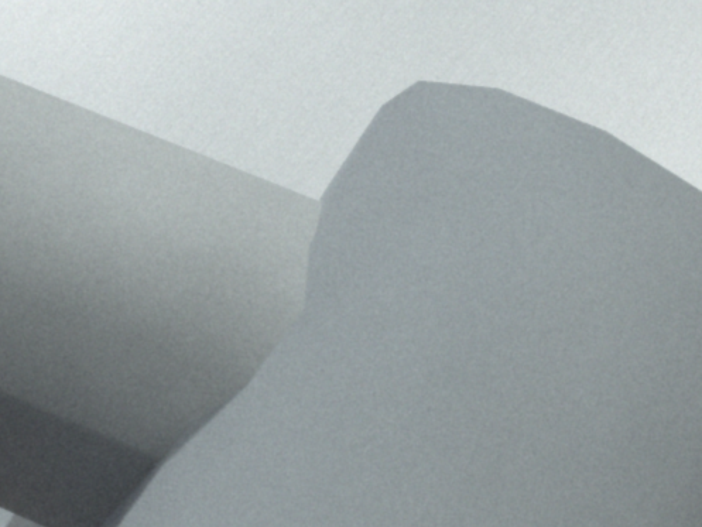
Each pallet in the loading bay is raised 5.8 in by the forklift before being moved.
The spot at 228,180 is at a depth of 19.1 in.
